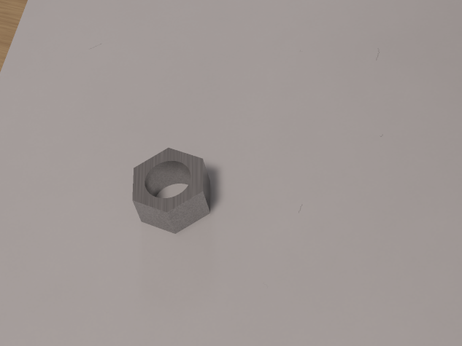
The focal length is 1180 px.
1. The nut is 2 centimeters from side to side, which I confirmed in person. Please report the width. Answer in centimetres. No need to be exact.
2 centimeters
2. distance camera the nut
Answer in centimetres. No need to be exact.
About 30 centimeters
